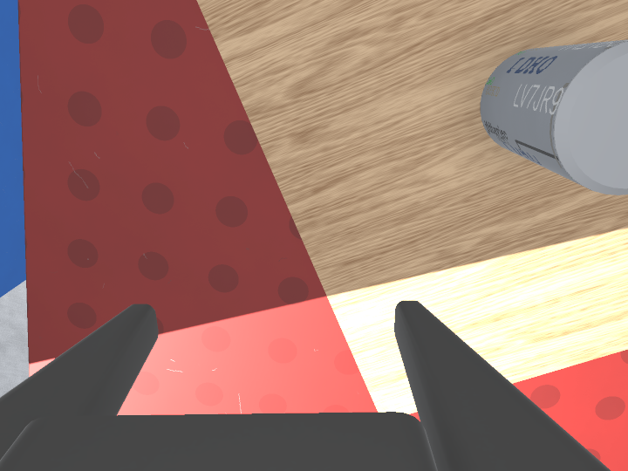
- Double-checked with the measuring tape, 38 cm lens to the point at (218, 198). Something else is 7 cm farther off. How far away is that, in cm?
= 45
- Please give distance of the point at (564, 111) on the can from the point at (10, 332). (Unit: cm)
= 169
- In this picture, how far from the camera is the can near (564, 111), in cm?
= 22
